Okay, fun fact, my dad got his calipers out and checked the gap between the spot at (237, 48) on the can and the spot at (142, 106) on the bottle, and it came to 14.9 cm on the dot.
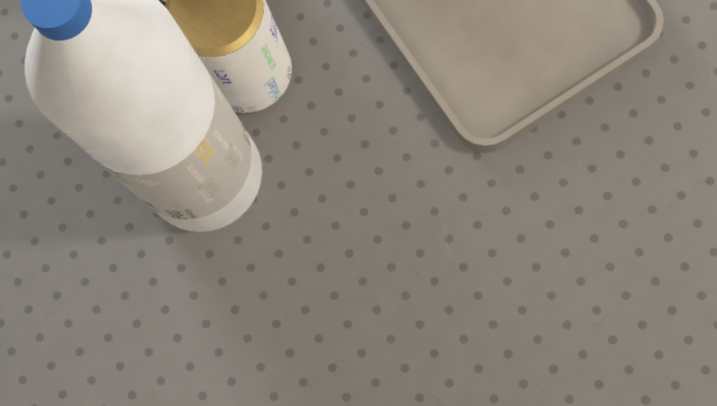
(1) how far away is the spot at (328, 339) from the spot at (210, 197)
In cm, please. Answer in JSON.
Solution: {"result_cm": 13.5}
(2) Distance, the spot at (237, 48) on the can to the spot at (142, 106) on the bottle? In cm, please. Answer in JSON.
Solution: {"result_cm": 14.9}
